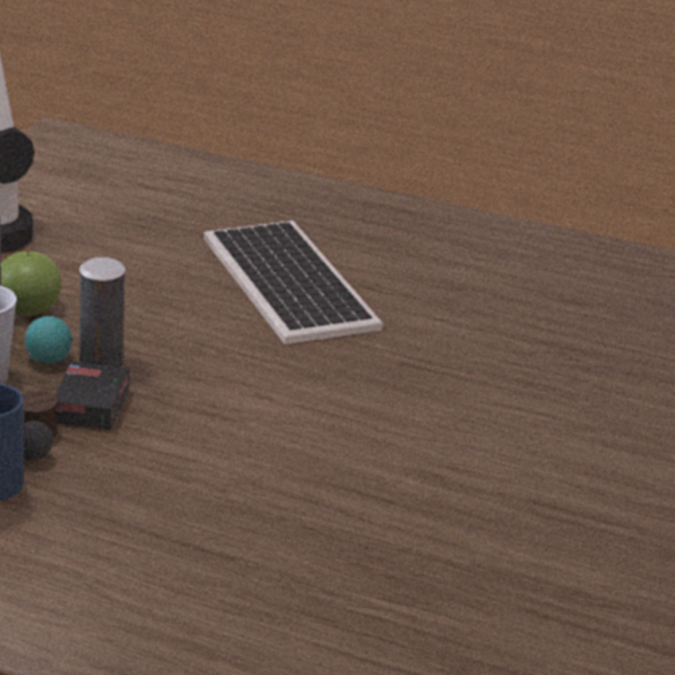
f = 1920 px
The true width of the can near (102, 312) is 5 centimeters.
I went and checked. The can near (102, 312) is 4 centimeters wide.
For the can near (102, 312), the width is 4 centimeters.
